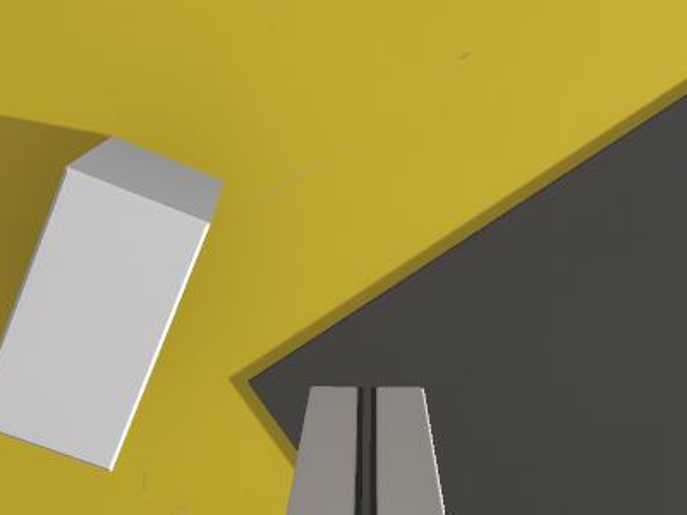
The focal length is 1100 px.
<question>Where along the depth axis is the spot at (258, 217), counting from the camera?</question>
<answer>32.1 cm</answer>
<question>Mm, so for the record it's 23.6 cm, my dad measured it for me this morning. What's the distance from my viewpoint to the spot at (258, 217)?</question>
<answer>23.6 cm</answer>
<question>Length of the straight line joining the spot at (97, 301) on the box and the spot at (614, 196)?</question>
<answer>11.6 cm</answer>
